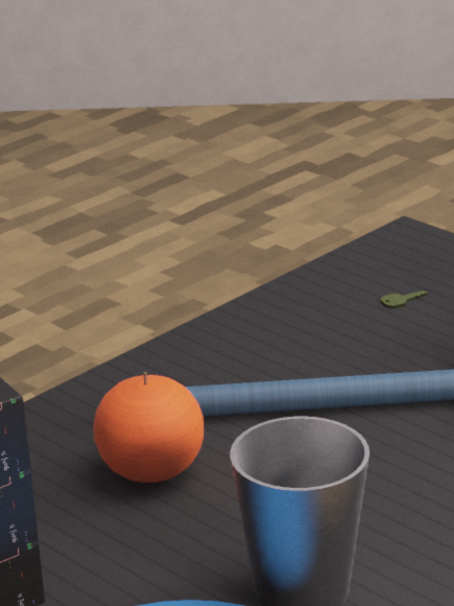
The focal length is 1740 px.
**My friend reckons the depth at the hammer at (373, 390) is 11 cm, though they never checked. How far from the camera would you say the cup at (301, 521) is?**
Roughly 111 cm.

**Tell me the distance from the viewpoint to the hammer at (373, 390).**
The camera is 139 cm from the hammer at (373, 390).

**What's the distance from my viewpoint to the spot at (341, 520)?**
About 113 cm.

